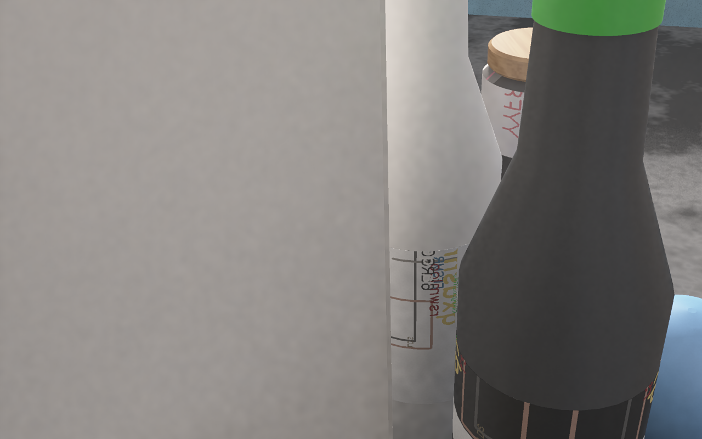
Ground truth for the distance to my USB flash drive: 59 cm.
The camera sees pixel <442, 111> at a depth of 26.4 cm.
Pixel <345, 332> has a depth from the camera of 22.6 cm.
